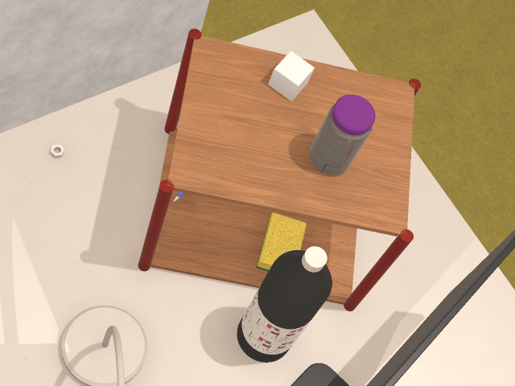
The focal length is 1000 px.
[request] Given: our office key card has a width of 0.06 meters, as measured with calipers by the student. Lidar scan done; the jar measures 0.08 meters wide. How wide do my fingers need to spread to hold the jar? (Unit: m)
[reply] 0.08 meters
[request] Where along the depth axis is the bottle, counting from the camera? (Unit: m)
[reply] 1.84 meters
